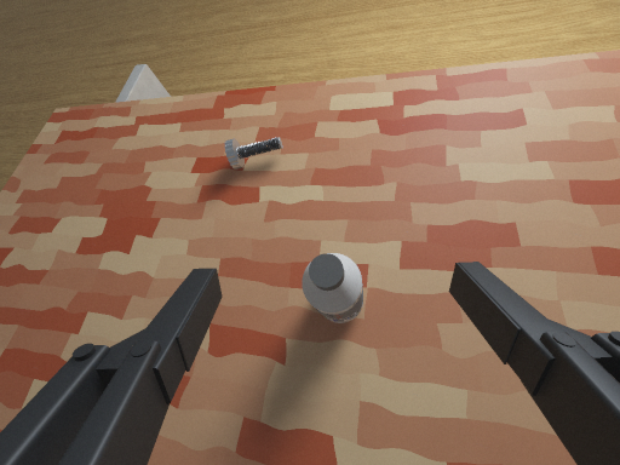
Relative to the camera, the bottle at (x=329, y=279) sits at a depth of 8.9 inches.
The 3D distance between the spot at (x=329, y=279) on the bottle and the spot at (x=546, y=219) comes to 11.8 inches.
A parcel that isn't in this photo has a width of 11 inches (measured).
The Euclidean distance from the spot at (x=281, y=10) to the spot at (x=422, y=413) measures 90 inches.
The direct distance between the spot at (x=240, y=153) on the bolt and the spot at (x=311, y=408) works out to 14.6 inches.
